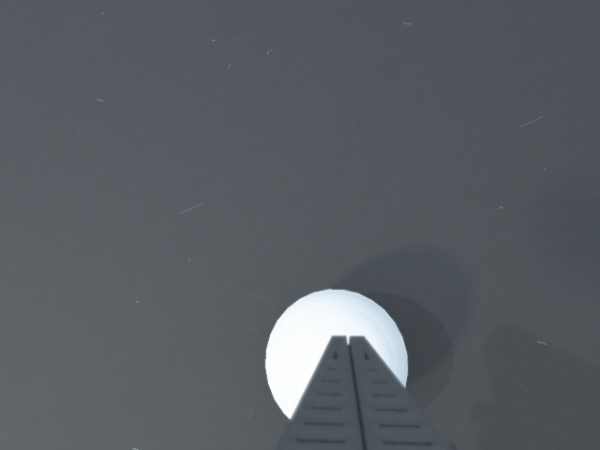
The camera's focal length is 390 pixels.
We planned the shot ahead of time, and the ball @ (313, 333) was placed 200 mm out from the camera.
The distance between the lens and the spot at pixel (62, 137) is 337 mm.
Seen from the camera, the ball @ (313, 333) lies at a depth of 200 mm.
